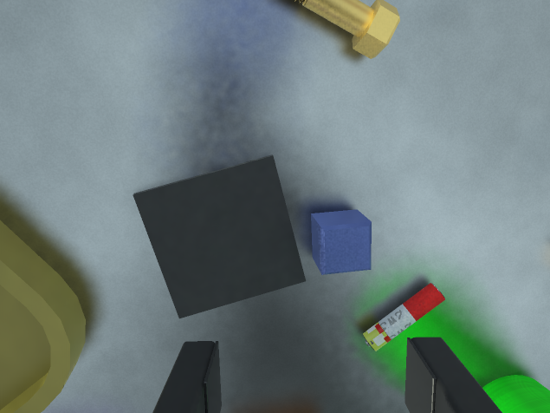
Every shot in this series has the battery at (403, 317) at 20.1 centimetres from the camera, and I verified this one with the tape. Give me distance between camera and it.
20.1 centimetres
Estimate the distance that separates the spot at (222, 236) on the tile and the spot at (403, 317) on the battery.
9.8 centimetres
